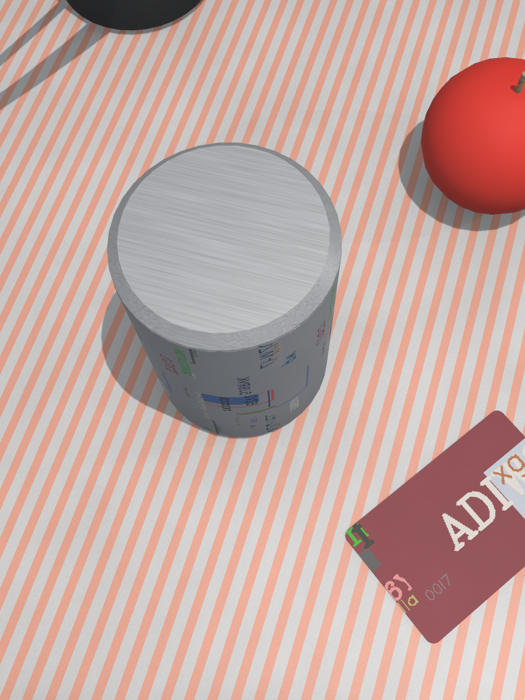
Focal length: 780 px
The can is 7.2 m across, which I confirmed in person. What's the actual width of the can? That 7.2 m doesn't fit this picture. I'd estimate 7.2 centimeters.
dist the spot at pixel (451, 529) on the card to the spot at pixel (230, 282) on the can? Approx. 14.9 centimeters.
